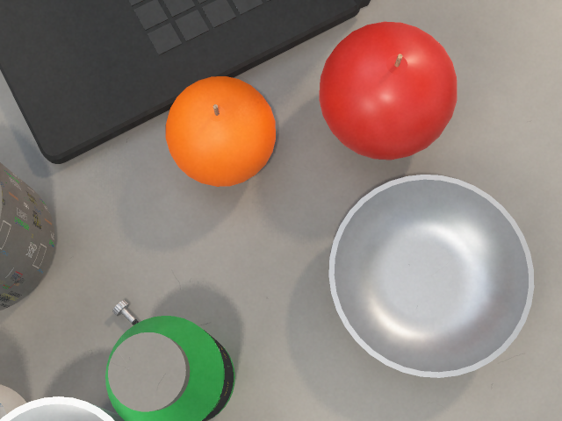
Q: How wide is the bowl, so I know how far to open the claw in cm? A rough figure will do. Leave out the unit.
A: 11
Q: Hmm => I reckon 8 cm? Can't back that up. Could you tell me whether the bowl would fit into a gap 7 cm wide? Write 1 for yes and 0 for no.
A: 0
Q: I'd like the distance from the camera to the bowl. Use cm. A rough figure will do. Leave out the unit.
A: 43
